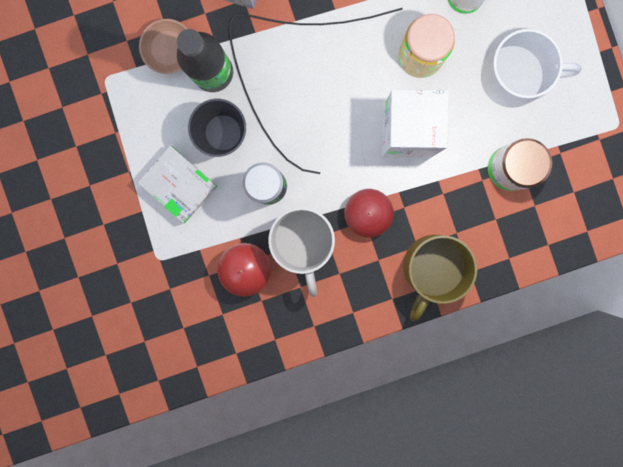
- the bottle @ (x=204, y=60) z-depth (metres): 1.2
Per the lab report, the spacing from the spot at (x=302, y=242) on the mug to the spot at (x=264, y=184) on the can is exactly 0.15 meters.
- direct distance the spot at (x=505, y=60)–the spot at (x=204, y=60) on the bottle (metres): 0.42
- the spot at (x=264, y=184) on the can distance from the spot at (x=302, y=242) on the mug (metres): 0.15
